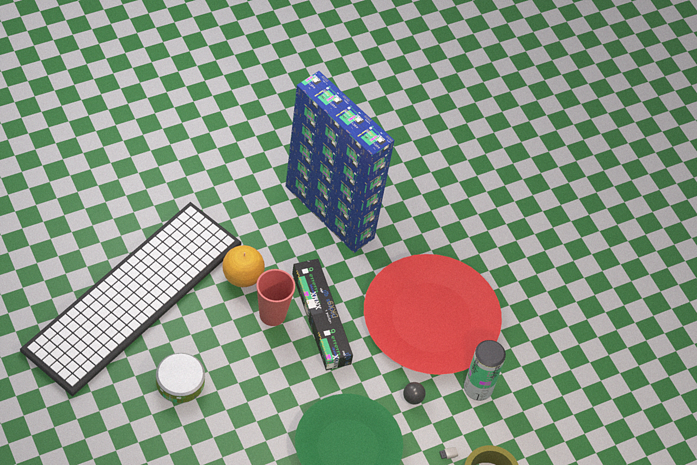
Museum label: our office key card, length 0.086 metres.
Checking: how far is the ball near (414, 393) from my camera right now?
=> Its depth is about 2.78 metres.
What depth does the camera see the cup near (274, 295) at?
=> Estimated at 2.87 metres.
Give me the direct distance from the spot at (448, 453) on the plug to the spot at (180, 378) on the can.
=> About 0.48 metres, straight-line.
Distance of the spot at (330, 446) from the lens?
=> Approximately 2.74 metres.
